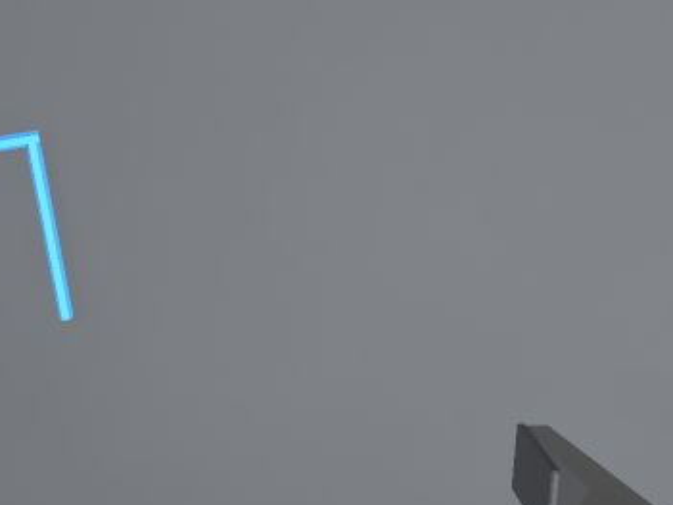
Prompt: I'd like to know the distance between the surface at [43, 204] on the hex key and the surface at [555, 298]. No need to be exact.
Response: The distance is about 13 centimeters.

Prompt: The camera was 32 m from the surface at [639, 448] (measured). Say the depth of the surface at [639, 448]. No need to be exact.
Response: That 32 m doesn't fit this picture. I'd estimate 32 centimeters.

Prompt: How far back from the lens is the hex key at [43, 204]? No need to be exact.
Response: The hex key at [43, 204] sits about 27 centimeters away.

